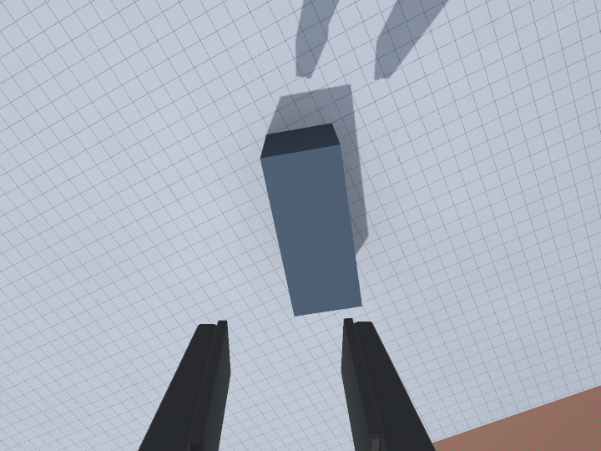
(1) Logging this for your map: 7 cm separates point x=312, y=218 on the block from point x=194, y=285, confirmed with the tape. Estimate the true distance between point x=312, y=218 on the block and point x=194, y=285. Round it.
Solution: 7 cm.
